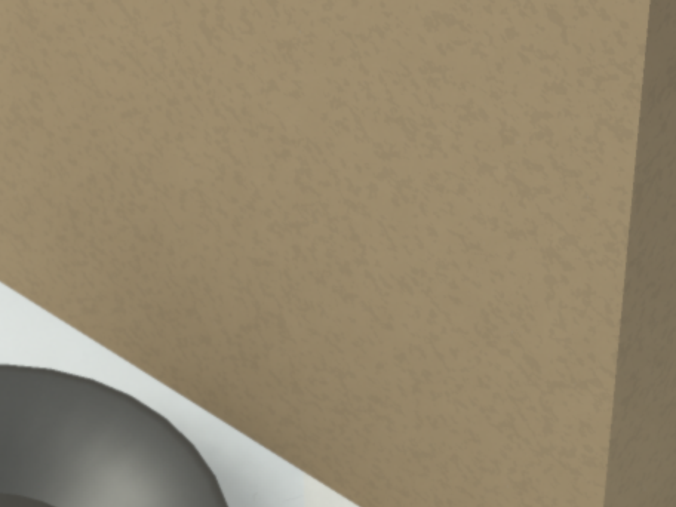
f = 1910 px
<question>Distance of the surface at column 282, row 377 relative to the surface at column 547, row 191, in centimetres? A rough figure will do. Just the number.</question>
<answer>14</answer>
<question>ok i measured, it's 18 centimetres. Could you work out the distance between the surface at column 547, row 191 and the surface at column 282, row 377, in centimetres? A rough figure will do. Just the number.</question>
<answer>18</answer>
